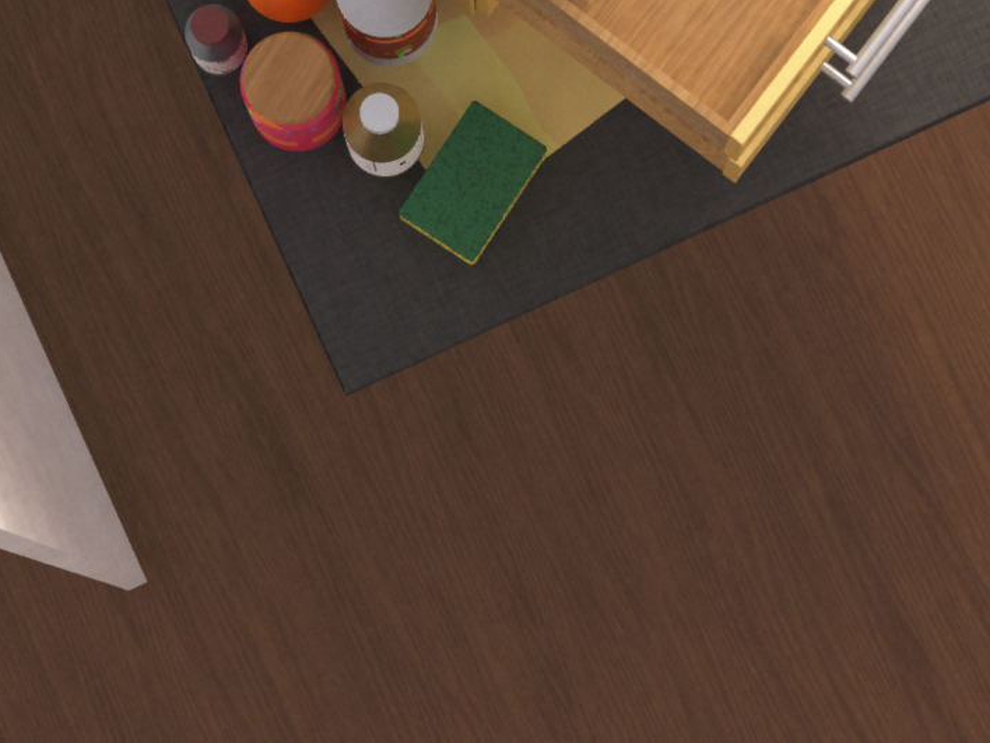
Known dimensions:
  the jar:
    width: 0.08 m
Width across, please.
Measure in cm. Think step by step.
Physical size ~ 8.0 cm (your figure)
So the width is 8.0 cm.
